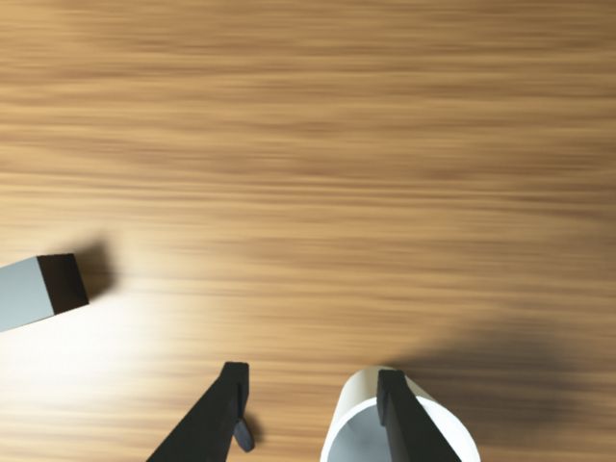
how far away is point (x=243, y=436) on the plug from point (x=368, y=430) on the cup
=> 8.7 centimetres
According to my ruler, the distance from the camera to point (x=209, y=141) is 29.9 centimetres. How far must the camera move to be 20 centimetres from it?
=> 9.9 centimetres
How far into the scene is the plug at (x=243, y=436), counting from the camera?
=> 28.5 centimetres
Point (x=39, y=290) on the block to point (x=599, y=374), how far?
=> 37.3 centimetres
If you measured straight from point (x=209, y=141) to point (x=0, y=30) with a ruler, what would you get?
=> 17.8 centimetres
